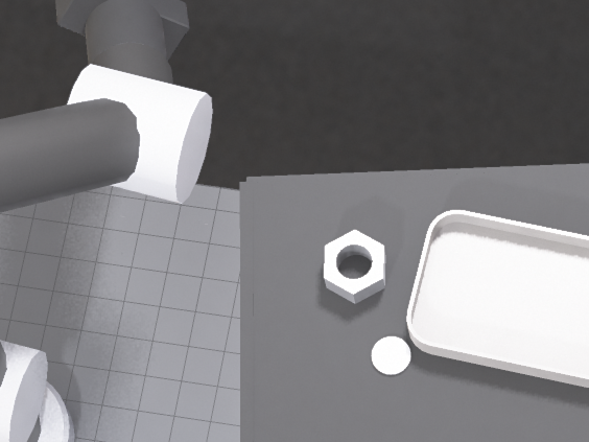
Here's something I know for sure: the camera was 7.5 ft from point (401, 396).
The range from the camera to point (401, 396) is 7.5 ft.
